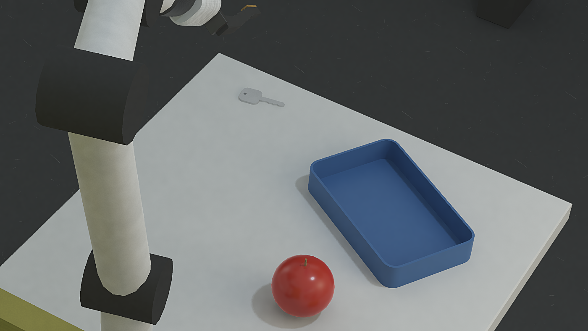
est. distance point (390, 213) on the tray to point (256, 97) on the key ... 0.26 metres
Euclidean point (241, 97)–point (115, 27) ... 0.72 metres
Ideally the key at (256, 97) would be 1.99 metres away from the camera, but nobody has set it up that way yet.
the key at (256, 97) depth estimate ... 2.11 metres
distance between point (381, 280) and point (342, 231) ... 0.09 metres
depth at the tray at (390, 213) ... 1.97 metres
